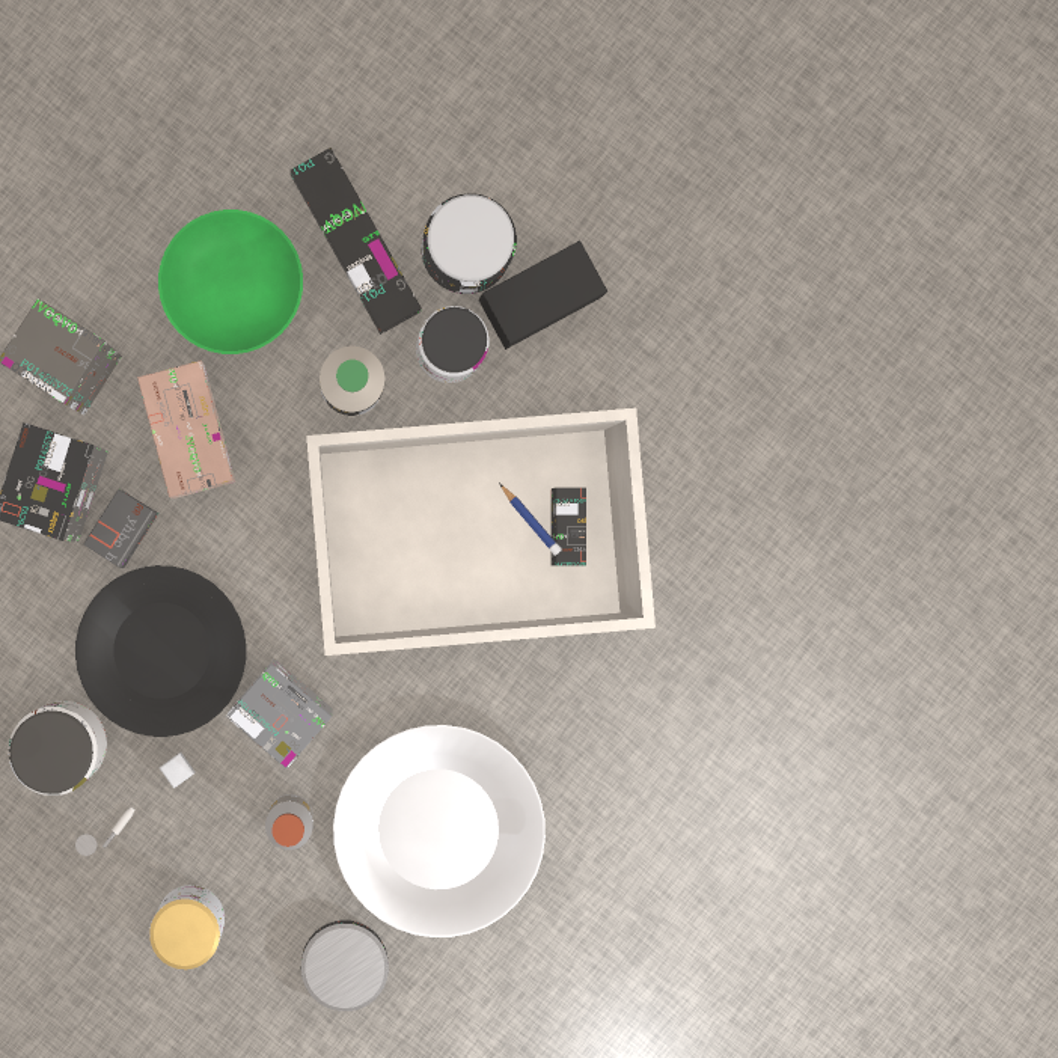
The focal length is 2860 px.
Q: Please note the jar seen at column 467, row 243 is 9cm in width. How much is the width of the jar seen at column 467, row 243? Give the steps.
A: Actual size = 9.0 cm, as given
Answer: 9.0 cm
